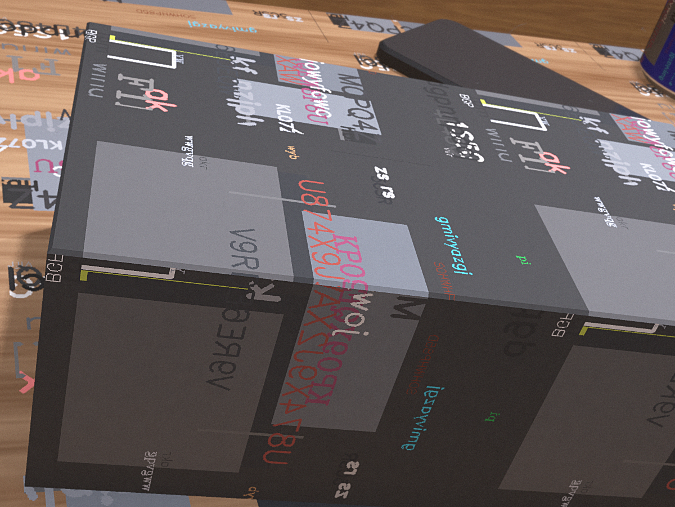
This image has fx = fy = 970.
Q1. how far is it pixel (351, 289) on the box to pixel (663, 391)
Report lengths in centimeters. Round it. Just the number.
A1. 8

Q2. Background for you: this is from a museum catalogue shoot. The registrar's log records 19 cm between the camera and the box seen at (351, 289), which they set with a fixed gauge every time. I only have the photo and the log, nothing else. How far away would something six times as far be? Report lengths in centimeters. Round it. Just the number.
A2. 114

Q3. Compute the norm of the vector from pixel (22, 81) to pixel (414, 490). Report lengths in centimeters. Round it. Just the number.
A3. 22

